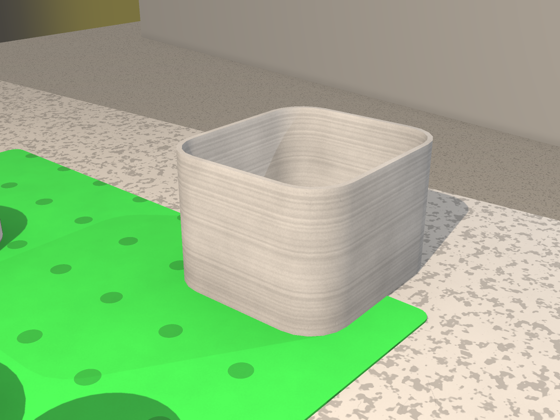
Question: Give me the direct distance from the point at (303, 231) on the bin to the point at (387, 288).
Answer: approx. 9 centimeters

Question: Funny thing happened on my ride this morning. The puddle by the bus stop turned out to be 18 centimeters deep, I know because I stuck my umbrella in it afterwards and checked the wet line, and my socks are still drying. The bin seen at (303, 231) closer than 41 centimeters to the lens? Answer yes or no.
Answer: yes

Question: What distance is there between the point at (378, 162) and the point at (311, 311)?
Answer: approx. 13 centimeters

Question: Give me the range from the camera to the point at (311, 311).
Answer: approx. 36 centimeters

